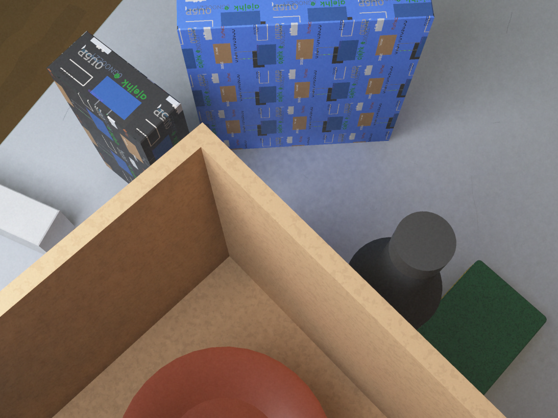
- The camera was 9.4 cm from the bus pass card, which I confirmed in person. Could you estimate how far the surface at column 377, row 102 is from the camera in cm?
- 52.1 cm
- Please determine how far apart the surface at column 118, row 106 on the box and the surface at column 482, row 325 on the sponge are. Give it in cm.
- 31.4 cm
